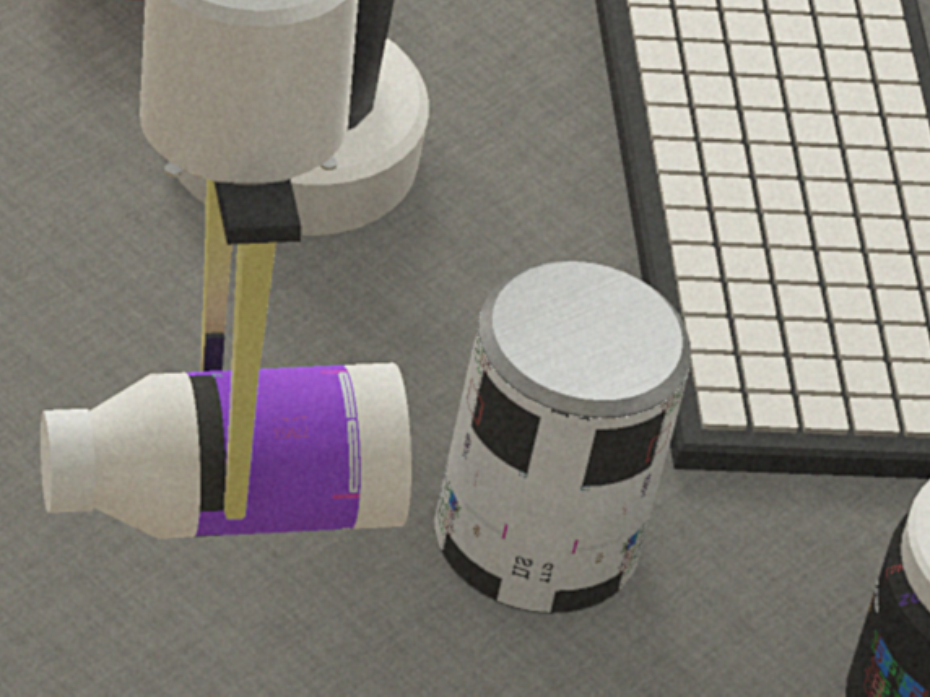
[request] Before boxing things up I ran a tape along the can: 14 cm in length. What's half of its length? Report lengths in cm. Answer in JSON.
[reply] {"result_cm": 7}
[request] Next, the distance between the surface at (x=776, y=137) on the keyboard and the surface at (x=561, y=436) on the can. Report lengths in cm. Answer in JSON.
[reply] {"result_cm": 31}
